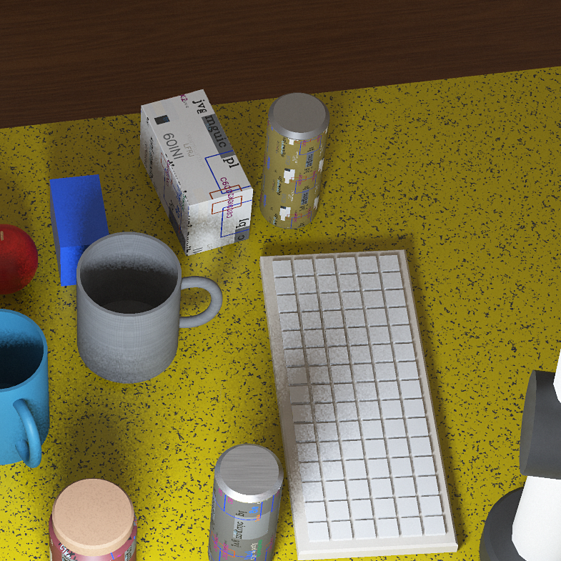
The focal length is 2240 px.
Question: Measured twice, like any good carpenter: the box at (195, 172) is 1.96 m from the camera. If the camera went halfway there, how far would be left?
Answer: It works out to 0.98 m.

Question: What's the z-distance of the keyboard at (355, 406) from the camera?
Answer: The depth is 1.88 m.

